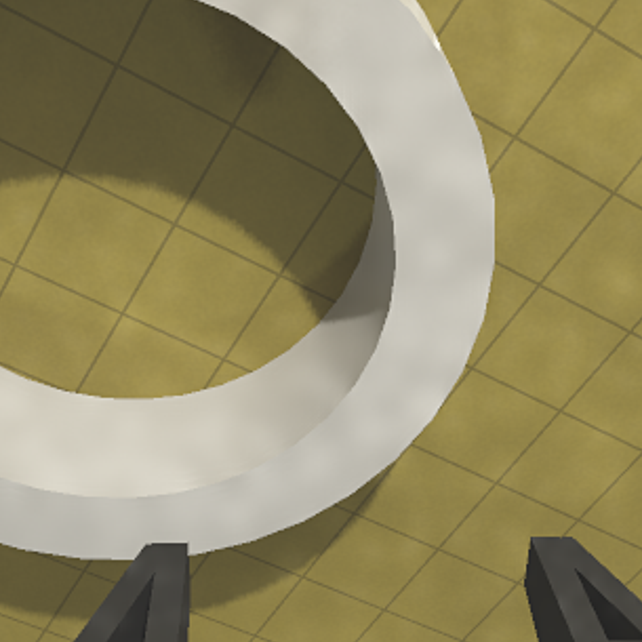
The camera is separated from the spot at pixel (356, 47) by 12 cm.
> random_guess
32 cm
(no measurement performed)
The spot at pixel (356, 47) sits 12 cm from the camera.
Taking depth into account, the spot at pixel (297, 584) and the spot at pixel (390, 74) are 11.1 cm apart.
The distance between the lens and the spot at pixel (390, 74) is 12.2 cm.
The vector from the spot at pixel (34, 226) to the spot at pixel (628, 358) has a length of 9.7 cm.
